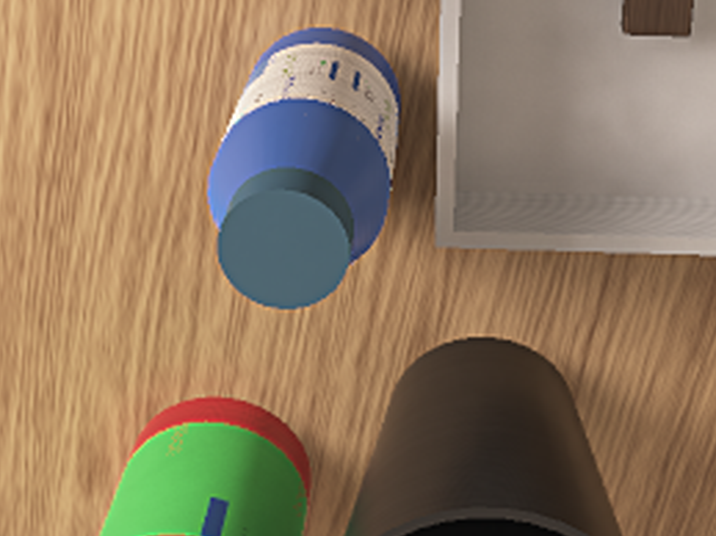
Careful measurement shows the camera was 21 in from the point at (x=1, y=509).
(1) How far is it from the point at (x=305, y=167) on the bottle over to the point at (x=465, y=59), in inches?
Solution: About 3.8 in.
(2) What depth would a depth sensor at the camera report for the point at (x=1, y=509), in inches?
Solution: 21 in.
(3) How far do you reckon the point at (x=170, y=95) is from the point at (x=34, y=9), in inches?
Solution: About 1.9 in.
